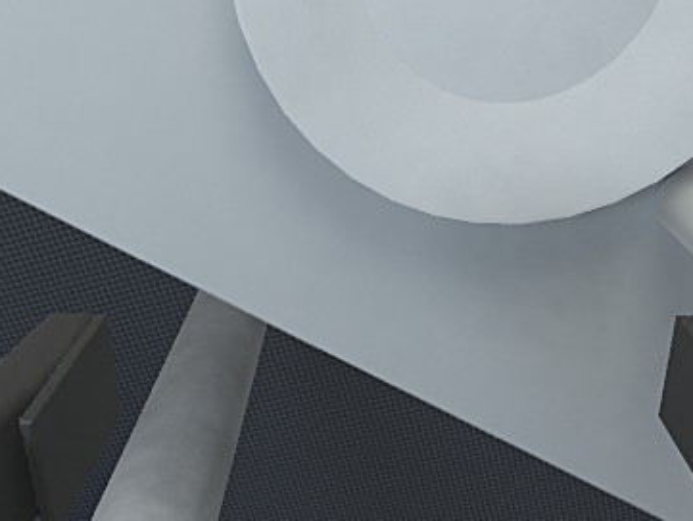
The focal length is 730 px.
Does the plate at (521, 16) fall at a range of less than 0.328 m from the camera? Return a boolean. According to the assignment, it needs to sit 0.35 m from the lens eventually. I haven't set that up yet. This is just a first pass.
true

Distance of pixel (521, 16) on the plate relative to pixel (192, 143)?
0.144 m

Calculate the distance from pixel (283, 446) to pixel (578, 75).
1.219 m

